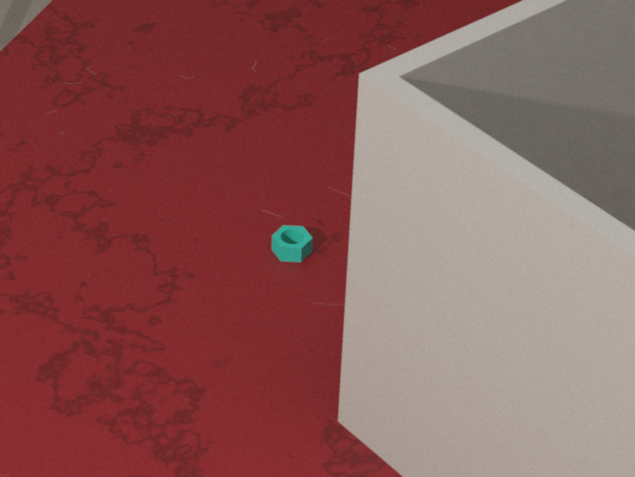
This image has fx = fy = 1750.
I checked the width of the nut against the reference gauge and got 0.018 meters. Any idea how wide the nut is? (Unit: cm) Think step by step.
Actual span = 1.8 cm (from the question)
There's nothing to calculate: the width is 1.8 cm.
